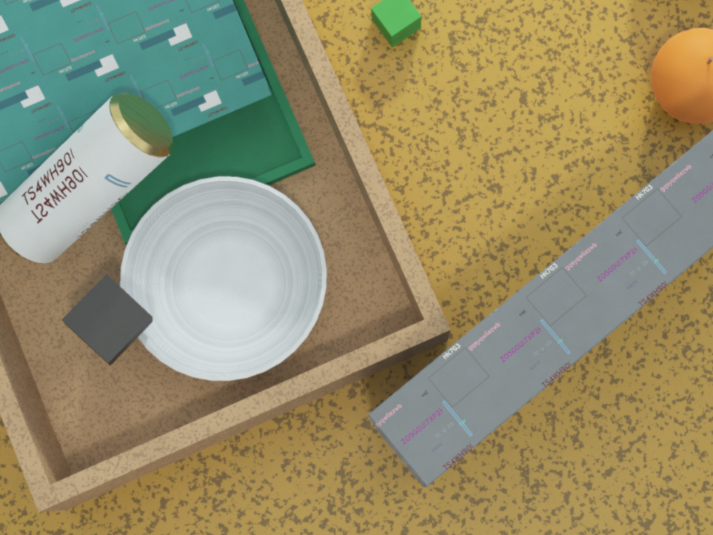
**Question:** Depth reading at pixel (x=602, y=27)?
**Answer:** about 102.6 centimetres

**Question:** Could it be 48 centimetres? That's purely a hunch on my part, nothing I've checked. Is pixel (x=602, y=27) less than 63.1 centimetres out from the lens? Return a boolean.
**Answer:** false

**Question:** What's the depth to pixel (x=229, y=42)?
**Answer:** about 94.9 centimetres

